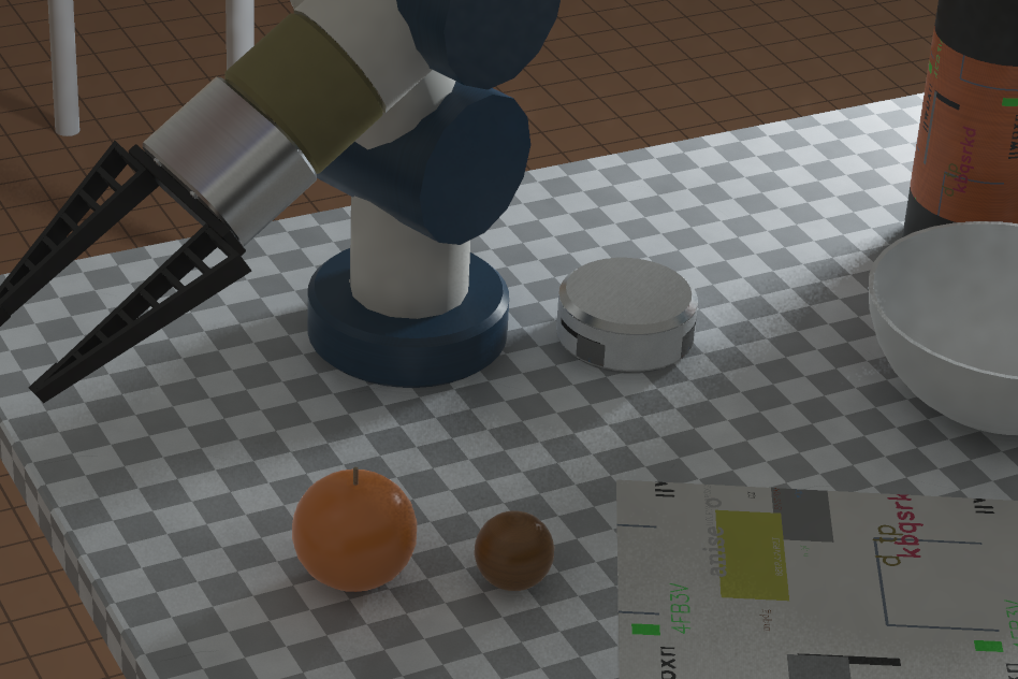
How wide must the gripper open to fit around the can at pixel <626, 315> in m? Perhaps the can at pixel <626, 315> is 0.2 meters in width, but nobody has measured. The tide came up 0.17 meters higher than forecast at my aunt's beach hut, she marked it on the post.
0.08
